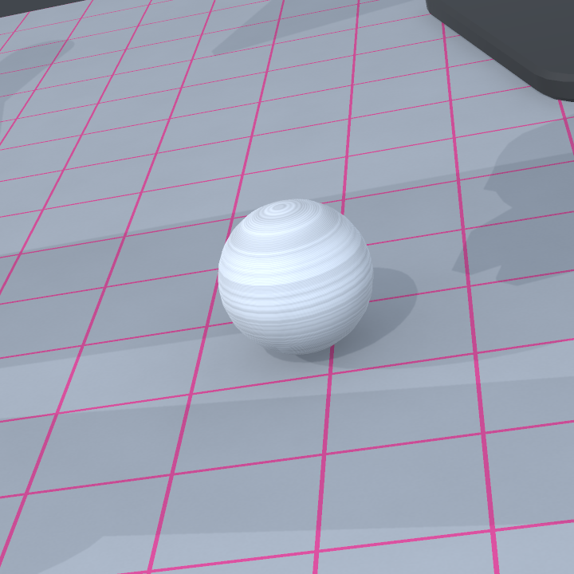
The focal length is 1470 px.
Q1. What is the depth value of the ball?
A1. 35.7 centimetres

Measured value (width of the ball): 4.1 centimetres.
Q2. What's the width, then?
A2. 4.1 centimetres

